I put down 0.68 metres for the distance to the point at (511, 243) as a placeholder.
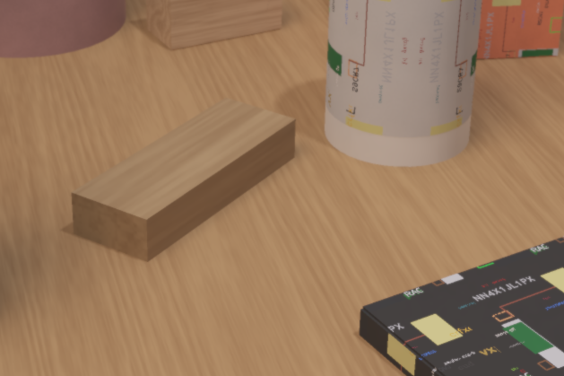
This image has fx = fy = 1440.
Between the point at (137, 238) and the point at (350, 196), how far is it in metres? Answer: 0.103 metres
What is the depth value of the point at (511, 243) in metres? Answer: 0.597 metres
